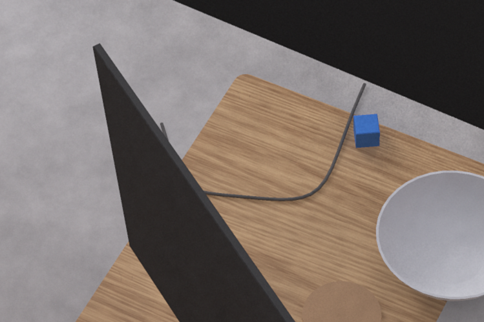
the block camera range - 211 centimeters
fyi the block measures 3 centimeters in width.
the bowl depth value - 196 centimeters
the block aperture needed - 3 centimeters
